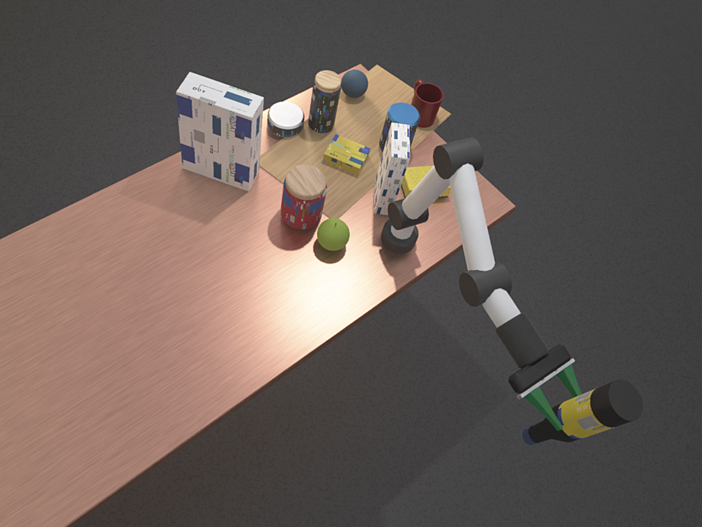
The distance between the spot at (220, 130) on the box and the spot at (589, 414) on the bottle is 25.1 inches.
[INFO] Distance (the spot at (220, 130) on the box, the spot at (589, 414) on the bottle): 25.1 inches.
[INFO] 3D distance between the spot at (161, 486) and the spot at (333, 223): 25.4 inches.
